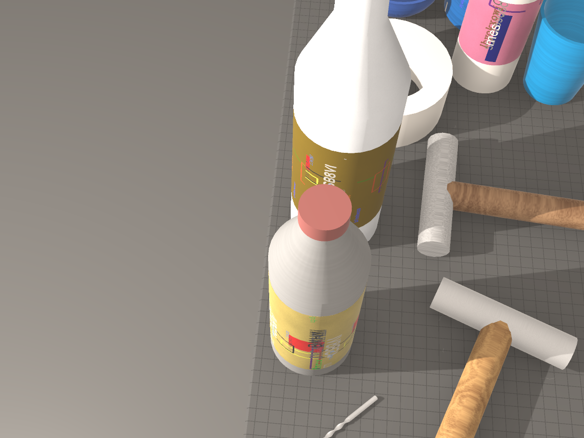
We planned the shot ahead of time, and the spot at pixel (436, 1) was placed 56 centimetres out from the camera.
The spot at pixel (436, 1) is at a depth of 56 centimetres.
